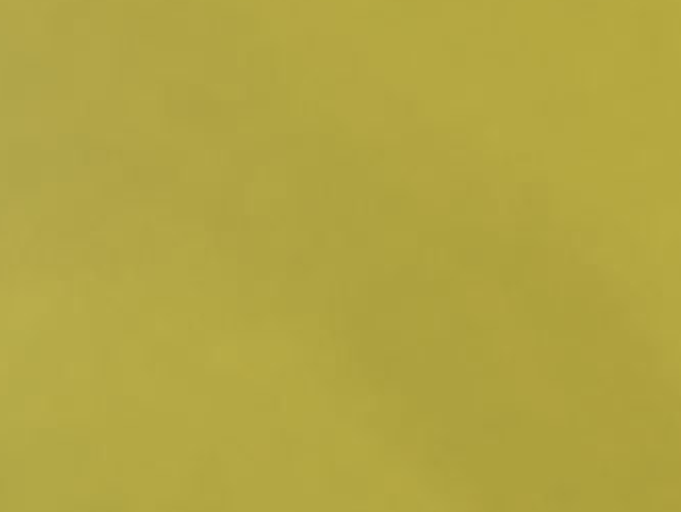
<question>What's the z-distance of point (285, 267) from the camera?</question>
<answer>About 5 in.</answer>
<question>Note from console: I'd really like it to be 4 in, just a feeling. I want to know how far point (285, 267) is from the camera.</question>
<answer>About 5 in.</answer>
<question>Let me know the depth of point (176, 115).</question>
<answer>About 5 in.</answer>
